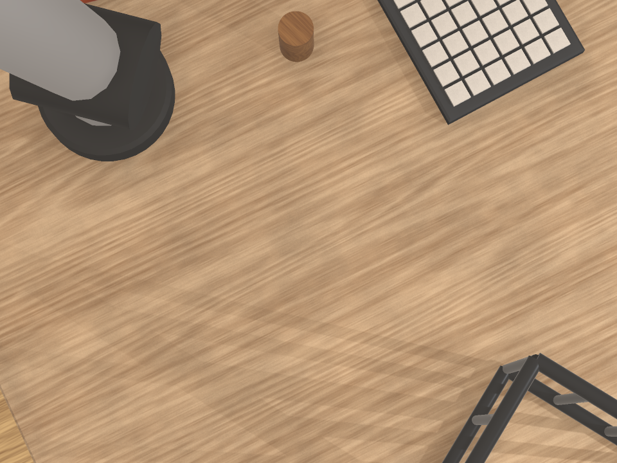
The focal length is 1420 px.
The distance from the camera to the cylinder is 1149 mm.
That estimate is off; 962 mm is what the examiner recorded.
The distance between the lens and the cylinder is 962 mm.
